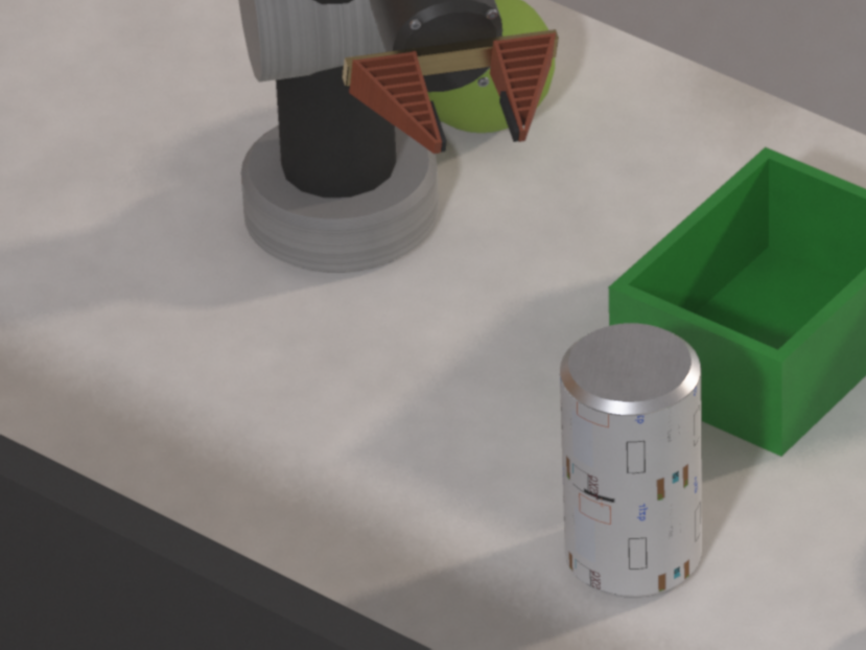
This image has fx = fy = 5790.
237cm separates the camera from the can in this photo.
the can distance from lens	237cm
